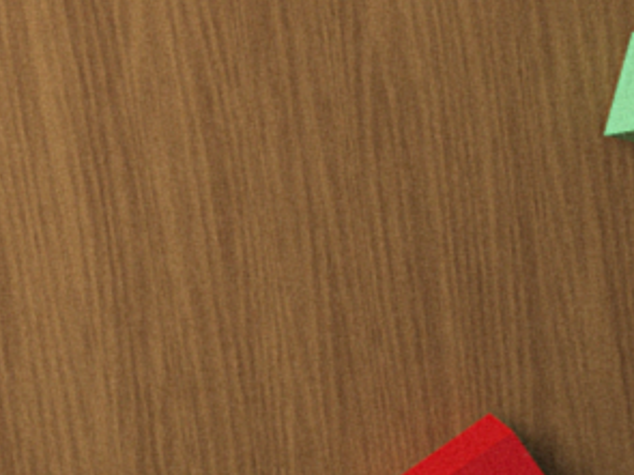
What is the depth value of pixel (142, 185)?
about 25.5 centimetres
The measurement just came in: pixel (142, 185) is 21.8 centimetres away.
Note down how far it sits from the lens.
21.8 centimetres
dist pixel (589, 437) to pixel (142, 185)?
about 15.1 centimetres
